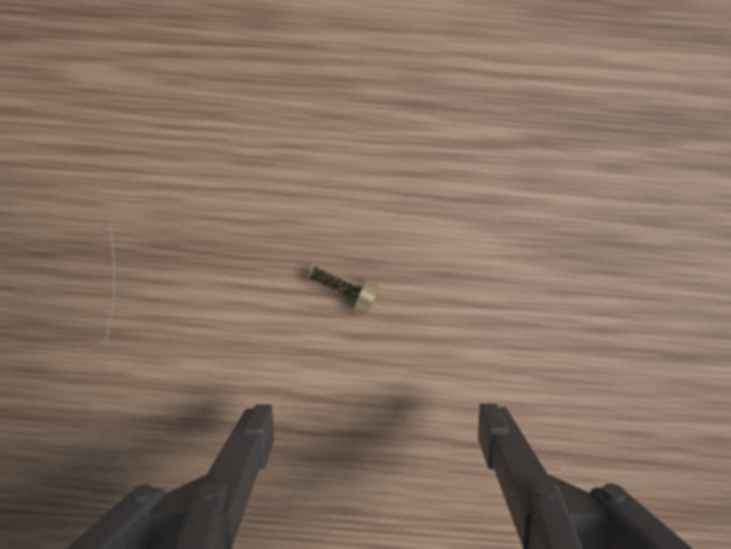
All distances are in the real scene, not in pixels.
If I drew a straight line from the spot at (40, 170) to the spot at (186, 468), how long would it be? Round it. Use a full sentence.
Measured in 3D, the distance from the spot at (40, 170) to the spot at (186, 468) is 12 cm.
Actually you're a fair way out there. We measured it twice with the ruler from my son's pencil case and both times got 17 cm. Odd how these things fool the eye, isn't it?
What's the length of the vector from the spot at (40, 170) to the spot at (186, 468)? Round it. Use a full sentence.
The Euclidean distance from the spot at (40, 170) to the spot at (186, 468) measures 17 cm.
